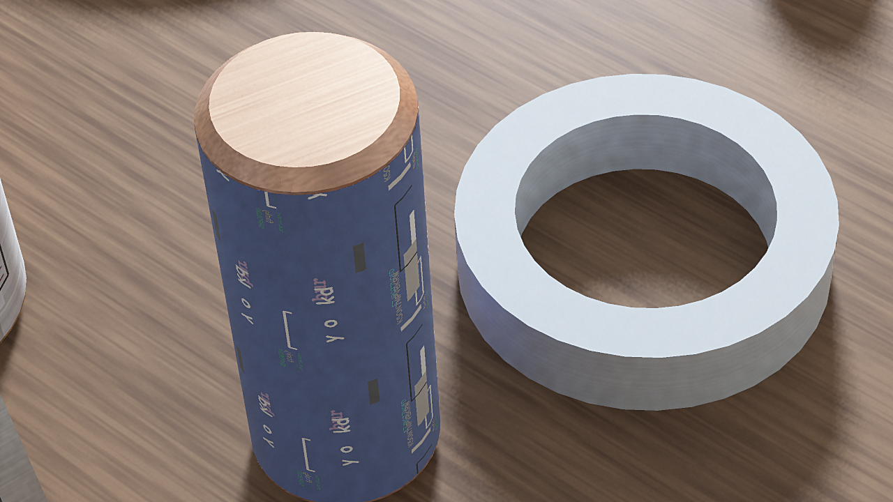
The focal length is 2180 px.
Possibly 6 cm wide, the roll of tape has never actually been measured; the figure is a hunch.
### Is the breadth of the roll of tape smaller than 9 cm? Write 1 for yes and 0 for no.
0

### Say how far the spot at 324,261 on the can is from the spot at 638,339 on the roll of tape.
approx. 12 cm

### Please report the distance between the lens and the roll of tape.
approx. 60 cm

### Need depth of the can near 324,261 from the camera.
approx. 52 cm

